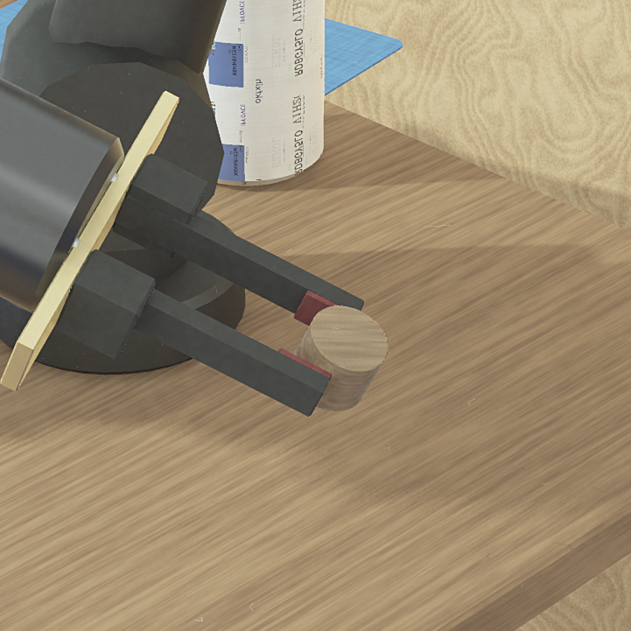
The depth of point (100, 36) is 1194 millimeters.
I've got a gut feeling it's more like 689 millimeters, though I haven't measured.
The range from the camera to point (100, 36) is 1194 millimeters.
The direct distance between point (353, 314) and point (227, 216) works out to 581 millimeters.
